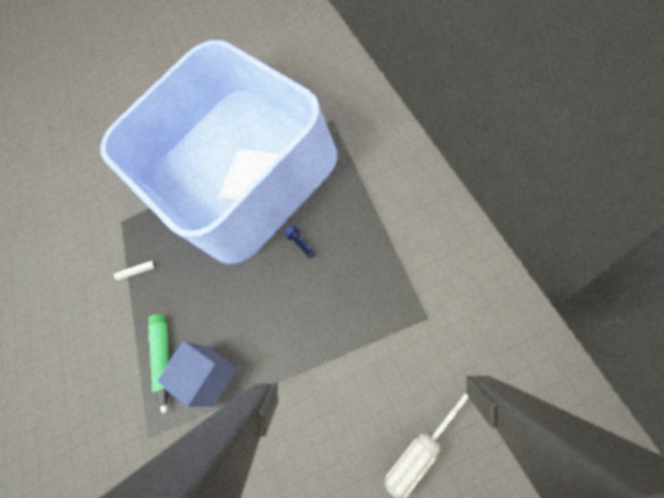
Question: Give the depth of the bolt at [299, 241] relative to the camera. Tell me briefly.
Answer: Around 17.1 inches.

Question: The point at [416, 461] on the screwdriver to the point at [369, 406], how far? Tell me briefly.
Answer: That's roughly 2.6 inches.

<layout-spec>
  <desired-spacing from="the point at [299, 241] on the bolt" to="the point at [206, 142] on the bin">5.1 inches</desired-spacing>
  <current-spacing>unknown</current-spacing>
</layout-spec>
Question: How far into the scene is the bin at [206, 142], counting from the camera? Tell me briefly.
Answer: Maybe 21.6 inches.

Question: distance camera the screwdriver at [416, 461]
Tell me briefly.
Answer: Roughly 12.2 inches.

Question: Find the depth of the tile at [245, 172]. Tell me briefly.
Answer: Its depth is about 19.8 inches.

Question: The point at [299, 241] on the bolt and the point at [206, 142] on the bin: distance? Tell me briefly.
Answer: Roughly 9.2 inches.

